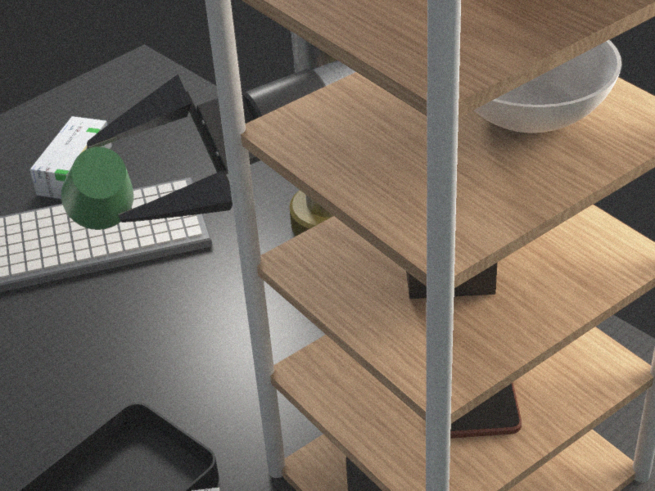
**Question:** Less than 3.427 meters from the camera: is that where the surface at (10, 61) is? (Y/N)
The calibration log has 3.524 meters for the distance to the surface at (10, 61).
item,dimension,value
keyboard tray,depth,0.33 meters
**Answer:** N

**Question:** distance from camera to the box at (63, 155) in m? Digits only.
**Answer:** 1.582

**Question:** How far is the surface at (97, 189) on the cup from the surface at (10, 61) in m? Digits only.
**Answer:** 2.55

